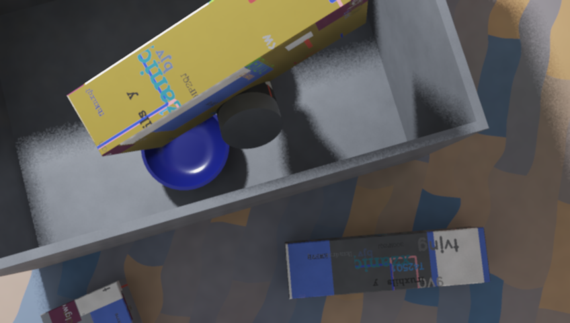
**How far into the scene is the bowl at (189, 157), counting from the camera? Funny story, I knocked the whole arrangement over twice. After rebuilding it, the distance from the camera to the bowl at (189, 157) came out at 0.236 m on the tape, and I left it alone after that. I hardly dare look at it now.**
0.236 m.

